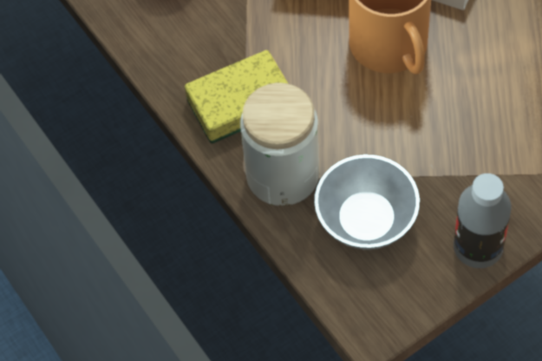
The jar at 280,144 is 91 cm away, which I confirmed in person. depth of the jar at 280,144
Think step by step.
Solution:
Distance from the camera ≈ 91.0 cm (your figure)
No estimate is needed, so the answer is 91.0 cm.
